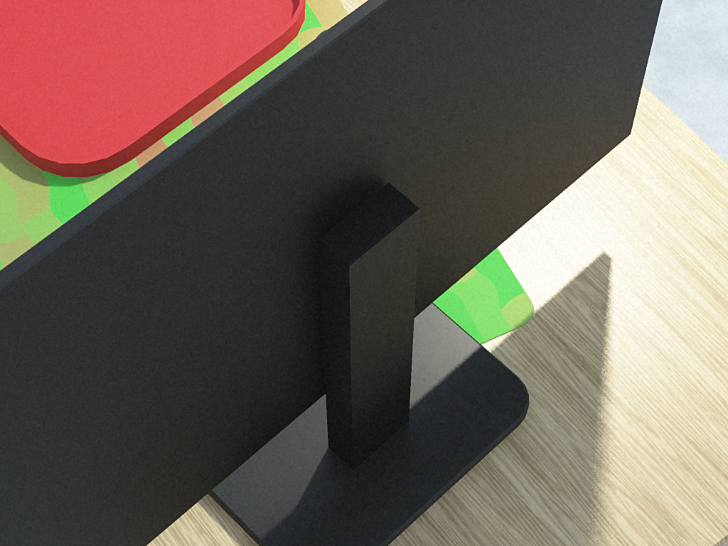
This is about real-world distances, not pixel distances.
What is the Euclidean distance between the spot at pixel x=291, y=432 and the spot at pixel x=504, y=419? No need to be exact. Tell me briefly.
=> Looks like 15 cm.
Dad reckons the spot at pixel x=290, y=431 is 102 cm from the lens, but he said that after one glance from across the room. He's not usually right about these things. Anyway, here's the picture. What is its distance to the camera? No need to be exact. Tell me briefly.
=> That's 112 cm.
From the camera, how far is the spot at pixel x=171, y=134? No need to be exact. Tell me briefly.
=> Looks like 126 cm.
